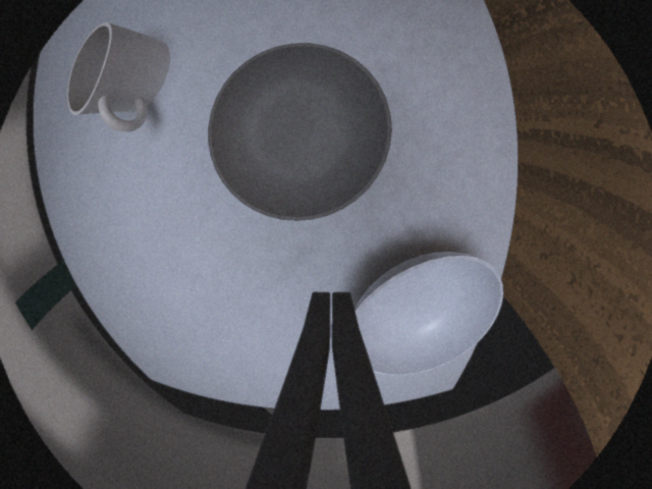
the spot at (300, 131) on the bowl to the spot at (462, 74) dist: 15 cm
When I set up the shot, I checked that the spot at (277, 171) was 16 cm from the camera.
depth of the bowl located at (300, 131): 14.6 cm
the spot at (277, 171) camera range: 16 cm
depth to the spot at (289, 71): 12 cm
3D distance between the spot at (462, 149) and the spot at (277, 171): 15.8 cm
